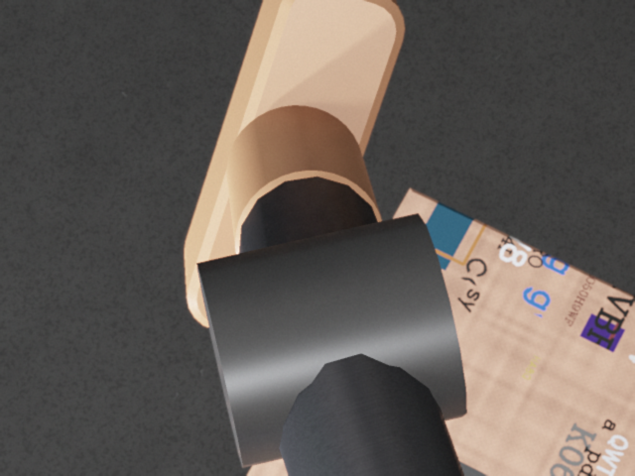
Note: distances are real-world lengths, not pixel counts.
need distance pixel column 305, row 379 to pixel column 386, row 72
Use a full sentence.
The 3D distance between pixel column 305, row 379 and pixel column 386, row 72 comes to 17.3 cm.
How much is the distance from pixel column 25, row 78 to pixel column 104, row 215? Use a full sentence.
The vector from pixel column 25, row 78 to pixel column 104, row 215 has a length of 13.6 cm.
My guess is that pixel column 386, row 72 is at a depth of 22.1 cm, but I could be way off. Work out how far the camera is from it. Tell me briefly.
Pixel column 386, row 72 is at a depth of 71.6 cm.
